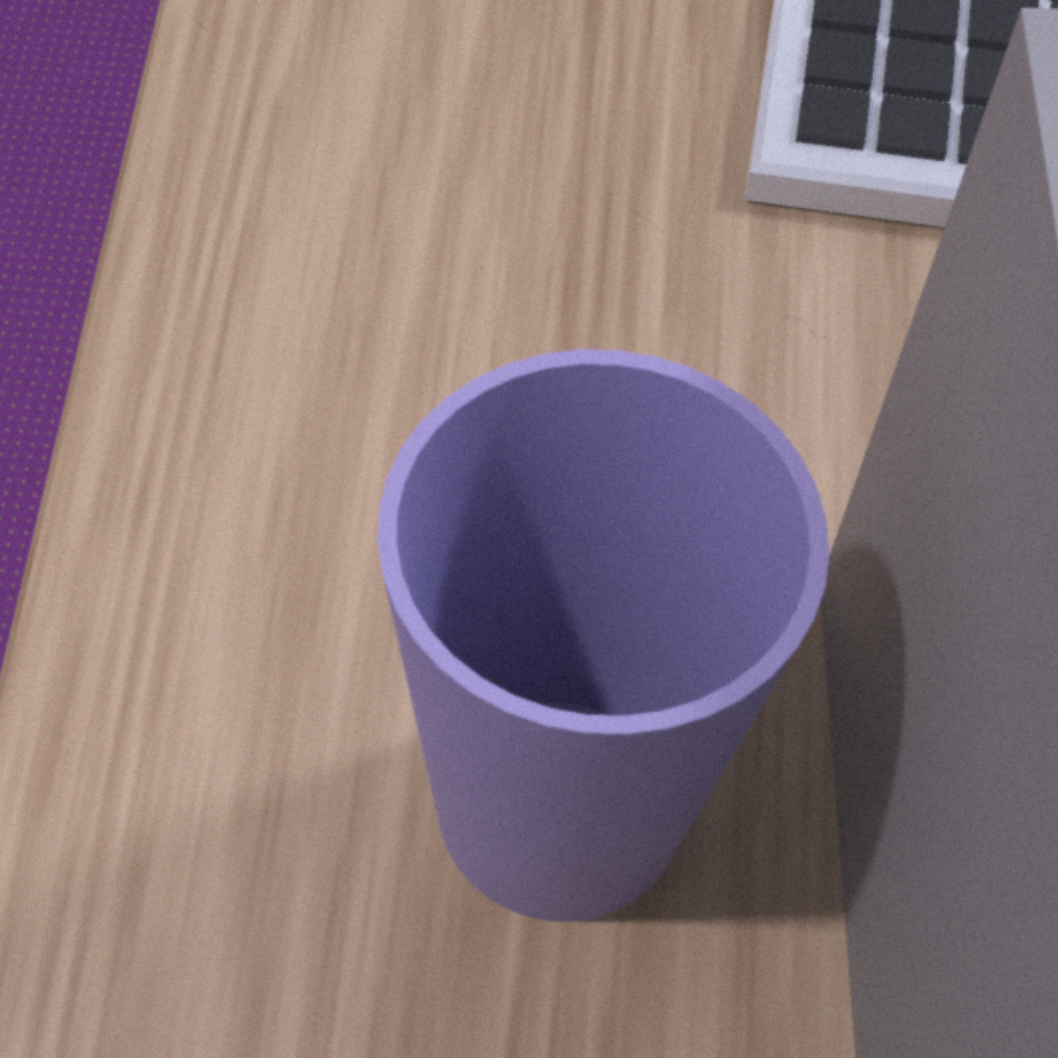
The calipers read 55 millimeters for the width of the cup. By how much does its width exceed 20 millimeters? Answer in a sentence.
Going by the figure you gave, it's 35 millimeters.
